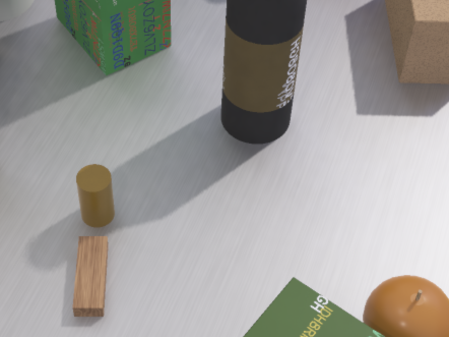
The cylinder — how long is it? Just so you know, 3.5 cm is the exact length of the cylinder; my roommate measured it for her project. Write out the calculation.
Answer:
Actual span ≈ 3.5 cm, as given
There's nothing to calculate: the length is 3.5 cm.
